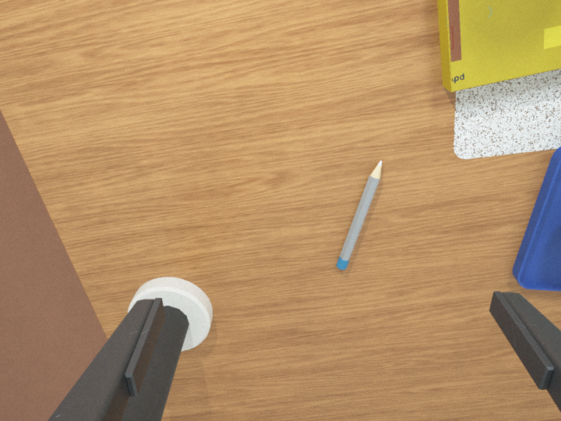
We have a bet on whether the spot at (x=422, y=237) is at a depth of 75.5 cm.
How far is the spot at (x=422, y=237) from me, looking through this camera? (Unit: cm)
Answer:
~44.9 centimeters
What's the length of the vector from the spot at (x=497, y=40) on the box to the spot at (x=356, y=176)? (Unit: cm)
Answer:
~15.8 centimeters
